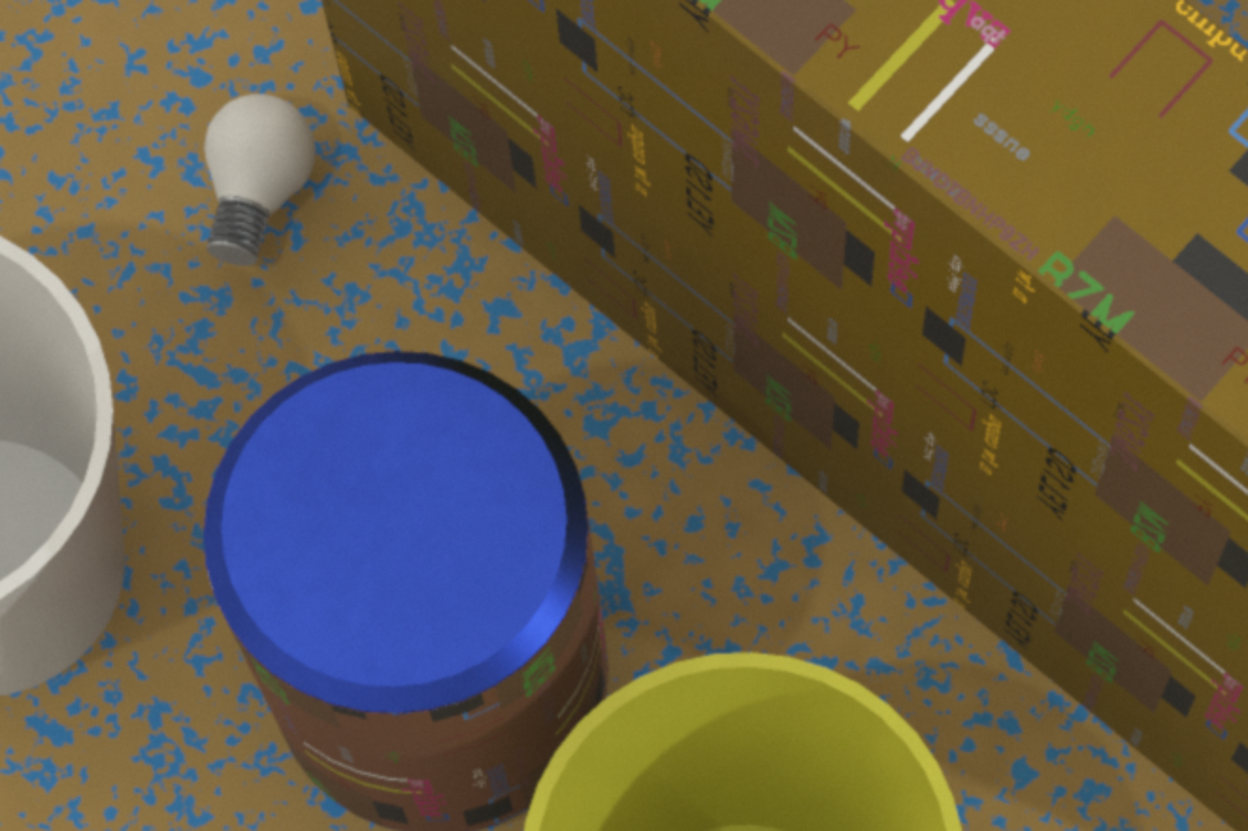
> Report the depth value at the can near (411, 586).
0.67m
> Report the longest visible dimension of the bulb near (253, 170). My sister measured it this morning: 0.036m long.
0.036m
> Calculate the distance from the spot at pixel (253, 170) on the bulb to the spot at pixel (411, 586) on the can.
0.166m
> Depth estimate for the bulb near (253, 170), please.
0.807m
